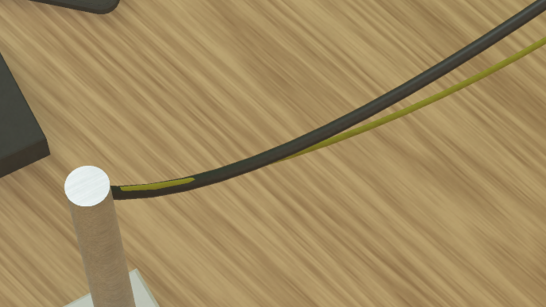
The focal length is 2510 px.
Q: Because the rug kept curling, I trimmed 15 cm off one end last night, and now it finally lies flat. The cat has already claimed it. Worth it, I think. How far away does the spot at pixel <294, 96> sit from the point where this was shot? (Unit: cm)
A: 132.6
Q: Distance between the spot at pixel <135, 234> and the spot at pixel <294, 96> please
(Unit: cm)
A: 11.4
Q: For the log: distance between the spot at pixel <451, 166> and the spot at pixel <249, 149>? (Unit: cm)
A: 10.6
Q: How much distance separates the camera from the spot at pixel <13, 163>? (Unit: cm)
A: 130.3
